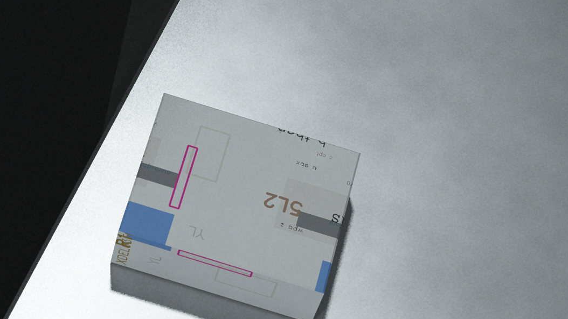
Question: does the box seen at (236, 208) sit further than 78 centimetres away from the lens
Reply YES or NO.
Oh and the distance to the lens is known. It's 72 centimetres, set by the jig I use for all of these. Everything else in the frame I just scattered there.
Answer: NO

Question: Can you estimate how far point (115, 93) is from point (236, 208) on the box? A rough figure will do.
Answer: Straight line: 83 centimetres.

